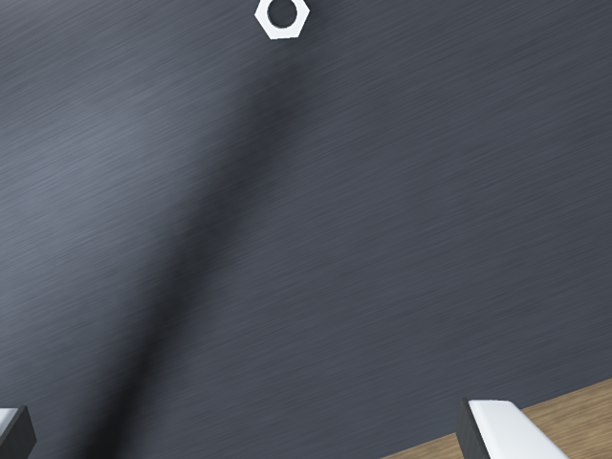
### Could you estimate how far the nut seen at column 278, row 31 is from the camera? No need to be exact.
~0.3 m

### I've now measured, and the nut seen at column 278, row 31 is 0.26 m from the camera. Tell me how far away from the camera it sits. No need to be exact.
0.26 m

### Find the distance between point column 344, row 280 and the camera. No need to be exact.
~0.33 m

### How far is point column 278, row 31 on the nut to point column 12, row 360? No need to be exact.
~0.26 m

